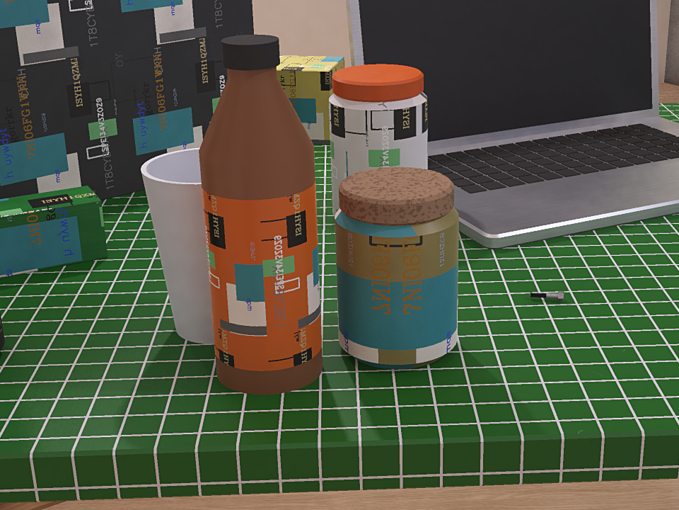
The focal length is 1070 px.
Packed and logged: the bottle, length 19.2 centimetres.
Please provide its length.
19.2 centimetres
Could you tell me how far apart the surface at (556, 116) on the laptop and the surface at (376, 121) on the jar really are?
30.8 centimetres
